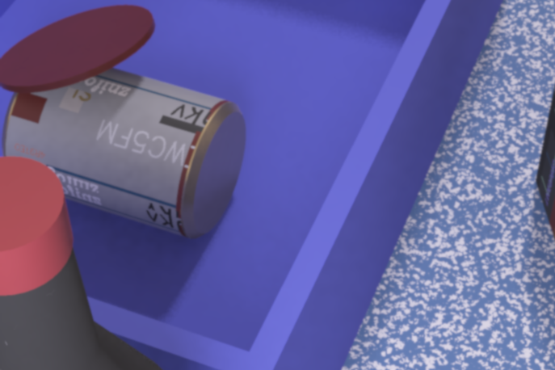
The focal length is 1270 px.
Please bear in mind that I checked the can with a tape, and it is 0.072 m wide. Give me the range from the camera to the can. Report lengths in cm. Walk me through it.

Actual size ~ 7.2 cm, as given
Edges: (102, 209), (143, 76)
Size in the image = sqrt((143 - 102)**2 + (209 - 76)**2) = 139 px
Depth = focal length * actual size / size in the image = 1270 * 7.2 / 139 = 65.8 cm
